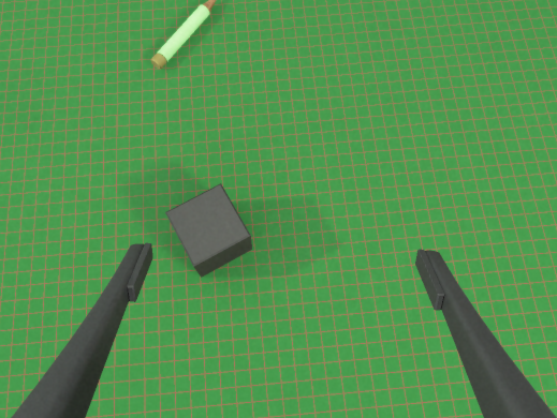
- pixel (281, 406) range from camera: 35.1cm
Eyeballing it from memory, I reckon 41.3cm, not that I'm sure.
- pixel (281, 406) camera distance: 35.1cm
